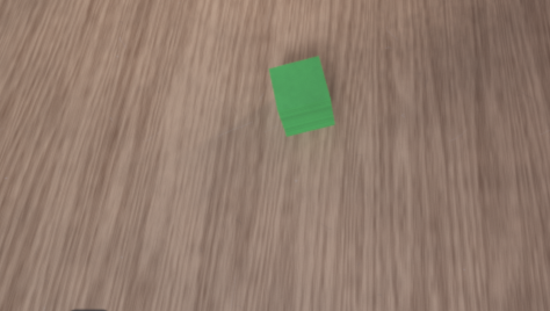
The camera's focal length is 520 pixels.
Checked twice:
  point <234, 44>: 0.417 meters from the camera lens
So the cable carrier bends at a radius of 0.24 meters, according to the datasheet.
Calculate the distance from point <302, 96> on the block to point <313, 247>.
Roughly 0.098 meters.
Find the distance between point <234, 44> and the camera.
0.417 meters.
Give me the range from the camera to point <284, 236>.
Roughly 0.338 meters.
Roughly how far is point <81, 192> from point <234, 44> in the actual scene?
Roughly 0.161 meters.
